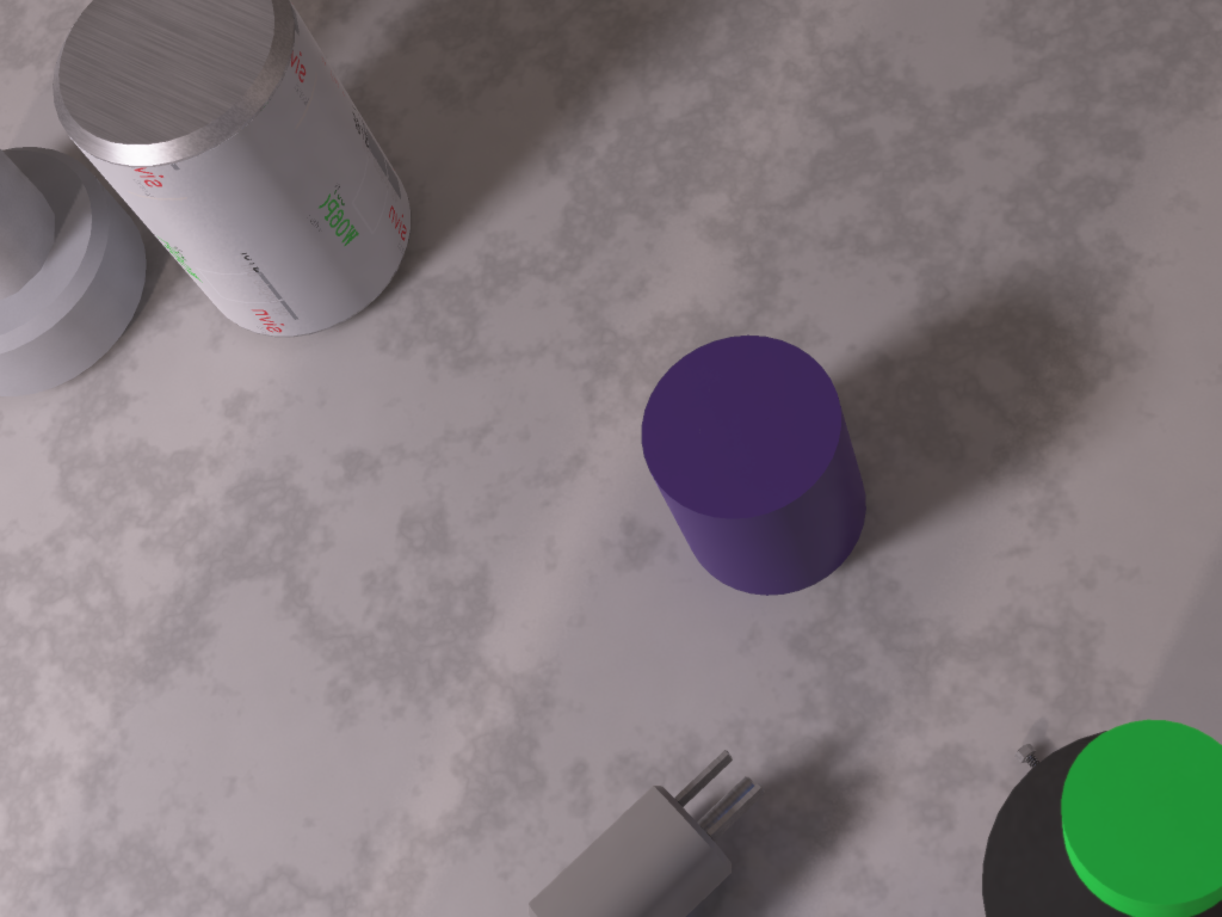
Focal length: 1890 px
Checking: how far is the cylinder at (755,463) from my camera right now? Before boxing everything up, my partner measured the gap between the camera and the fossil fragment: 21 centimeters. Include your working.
Physical size ≈ 5.2 cm
Endpoints: (661, 493), (850, 439)
Size in the image = √((850 − 661)² + (493 − 439)²) = 197 px
Distance = focal length × physical size ÷ size in the image = 1890 × 5.2 ÷ 197 = 49.9 cm
